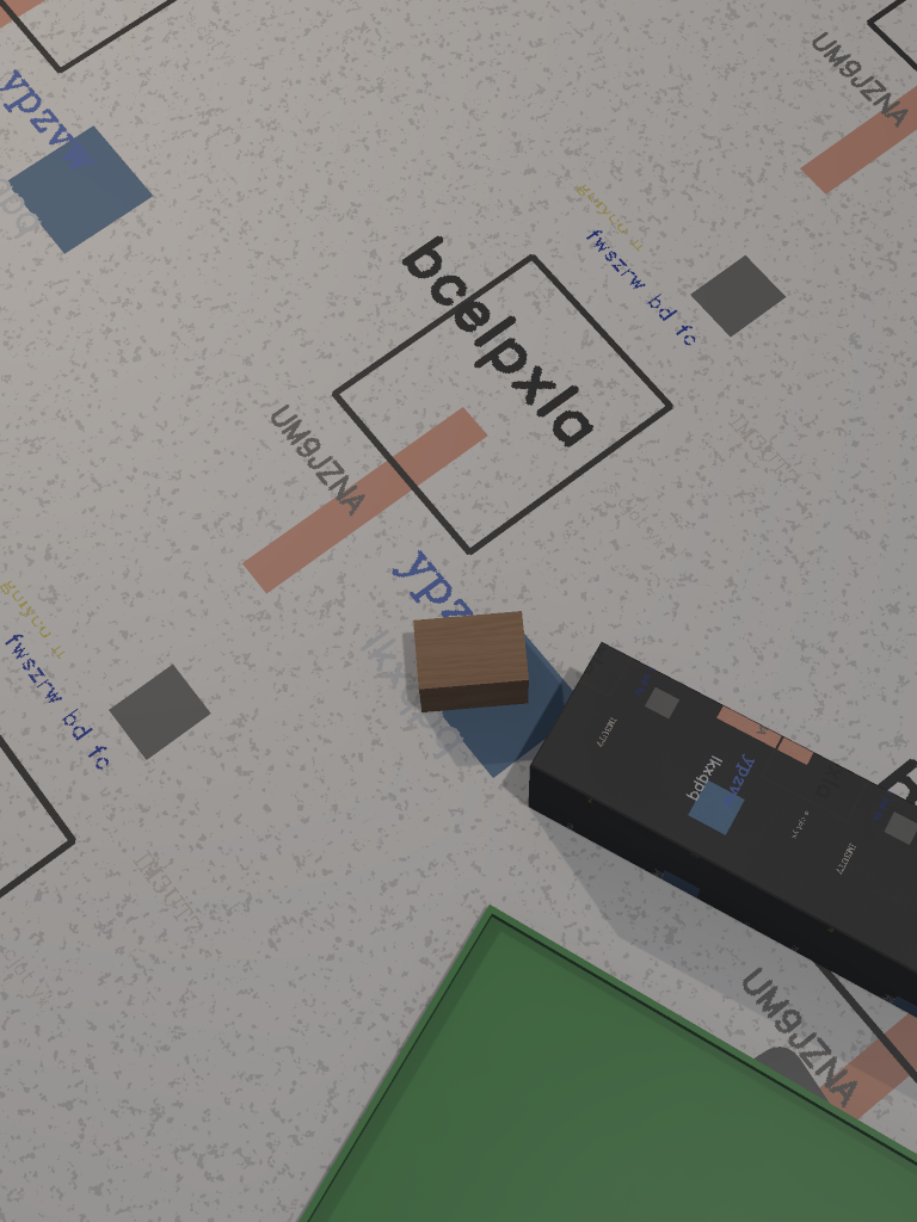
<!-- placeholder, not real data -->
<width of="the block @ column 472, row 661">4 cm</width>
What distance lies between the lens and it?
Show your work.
Real size ≈ 5.0 cm
Edge pixels: (416, 666), (526, 657)
Apparent size = √((526 − 416)² + (666 − 657)²) = 110 px
Focal length ≈ 1970 px
Depth = focal length × real size ÷ apparent size = 1970 × 5.0 ÷ 110 = 89.5 cm
